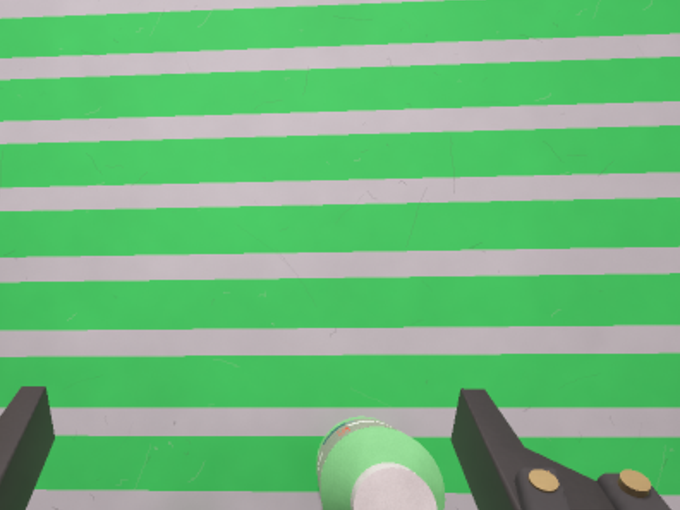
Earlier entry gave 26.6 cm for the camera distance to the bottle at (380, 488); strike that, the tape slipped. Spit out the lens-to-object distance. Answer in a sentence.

The depth is 23 cm.

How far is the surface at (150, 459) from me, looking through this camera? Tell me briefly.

33.8 cm, roughly.

